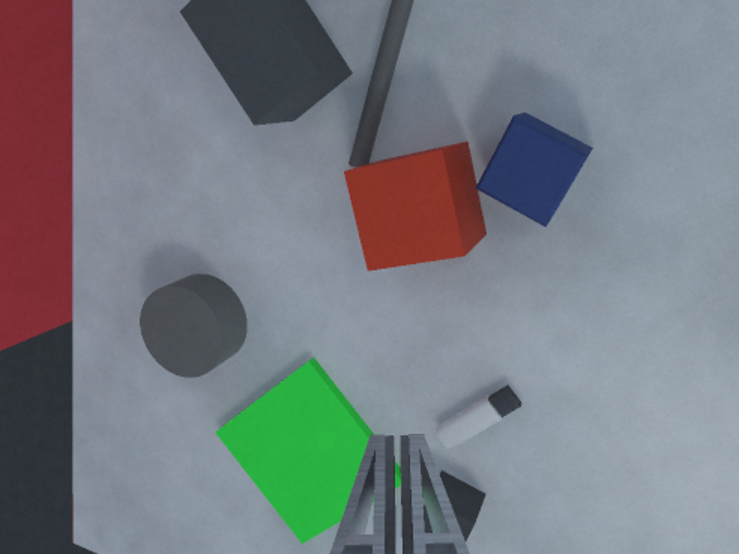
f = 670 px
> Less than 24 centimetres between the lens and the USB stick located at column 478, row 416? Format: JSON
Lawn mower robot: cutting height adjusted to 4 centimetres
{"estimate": false}
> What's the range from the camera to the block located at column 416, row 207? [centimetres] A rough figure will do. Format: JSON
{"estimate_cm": 28}
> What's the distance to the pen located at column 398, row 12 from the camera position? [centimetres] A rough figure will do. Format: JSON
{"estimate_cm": 30}
